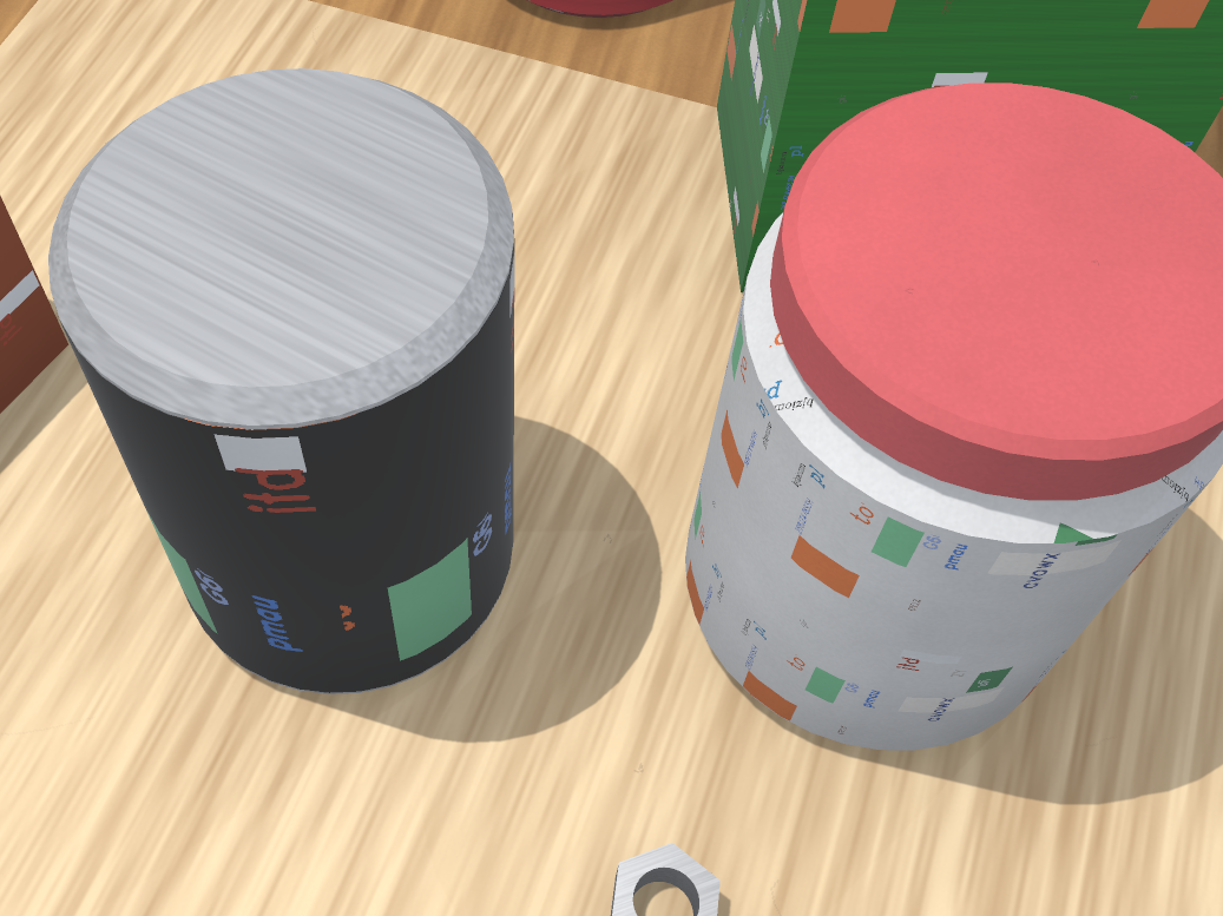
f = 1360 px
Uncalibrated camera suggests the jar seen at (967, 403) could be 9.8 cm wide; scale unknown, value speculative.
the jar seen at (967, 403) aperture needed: 7.3 cm
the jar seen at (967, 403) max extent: 12.8 cm
